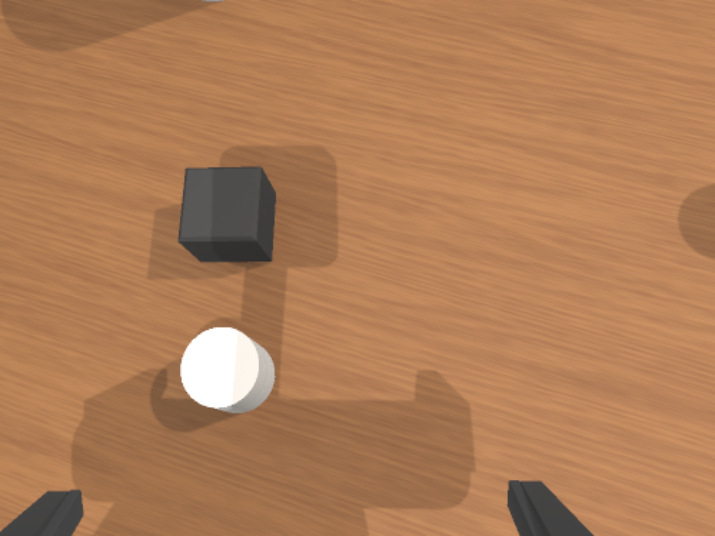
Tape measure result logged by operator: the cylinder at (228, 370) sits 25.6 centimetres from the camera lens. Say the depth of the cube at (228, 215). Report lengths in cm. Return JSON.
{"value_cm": 27}
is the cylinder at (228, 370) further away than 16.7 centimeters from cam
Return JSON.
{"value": true}
